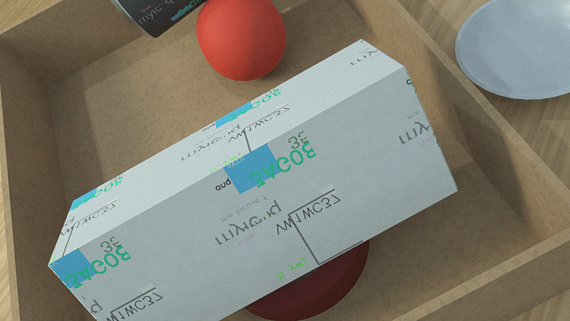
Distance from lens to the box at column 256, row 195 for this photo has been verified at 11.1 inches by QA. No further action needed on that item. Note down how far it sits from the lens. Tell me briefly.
11.1 inches from the camera.
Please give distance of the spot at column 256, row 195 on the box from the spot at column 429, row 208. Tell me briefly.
I get 5.4 inches.
